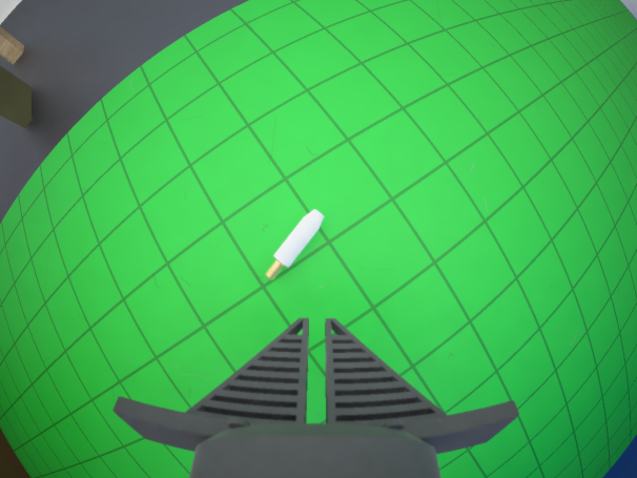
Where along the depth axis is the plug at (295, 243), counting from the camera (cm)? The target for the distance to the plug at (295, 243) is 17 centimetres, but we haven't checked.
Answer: approx. 15 centimetres
